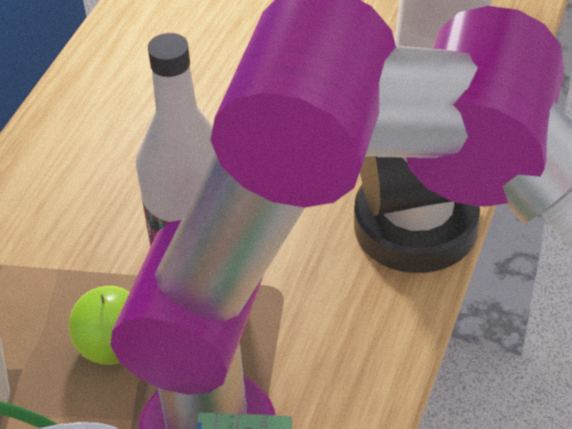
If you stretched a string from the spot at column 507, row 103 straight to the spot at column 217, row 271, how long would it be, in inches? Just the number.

8.3

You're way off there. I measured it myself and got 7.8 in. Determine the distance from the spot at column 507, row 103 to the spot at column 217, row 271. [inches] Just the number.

7.8

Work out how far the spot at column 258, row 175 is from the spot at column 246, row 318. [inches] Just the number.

7.6

